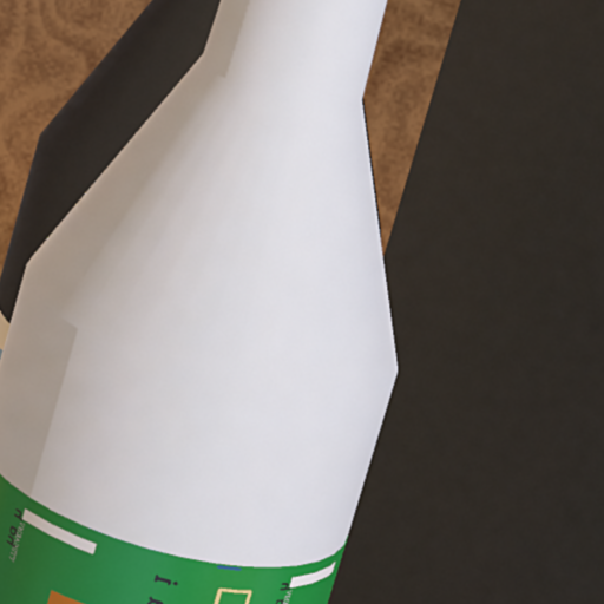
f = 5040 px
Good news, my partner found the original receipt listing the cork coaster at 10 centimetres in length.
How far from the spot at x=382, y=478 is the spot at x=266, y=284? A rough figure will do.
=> About 25 centimetres
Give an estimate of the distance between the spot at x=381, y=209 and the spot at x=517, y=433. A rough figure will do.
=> About 48 centimetres
